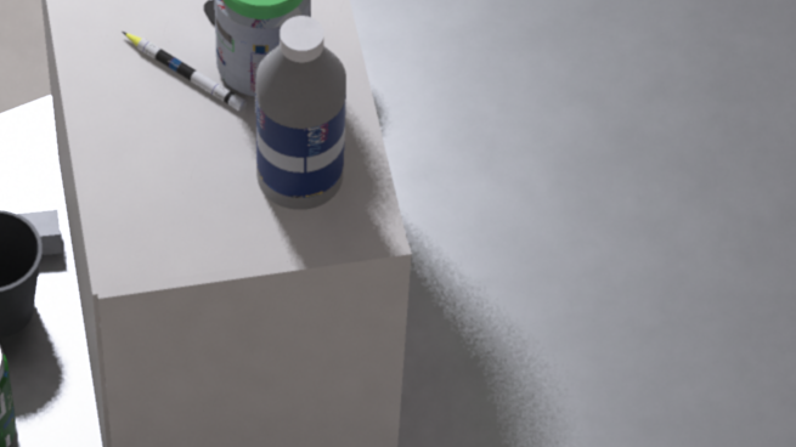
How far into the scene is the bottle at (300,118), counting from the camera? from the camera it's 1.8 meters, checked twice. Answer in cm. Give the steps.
Distance: about 180.0 cm, as given
There's nothing to calculate: the depth is 180.0 cm.
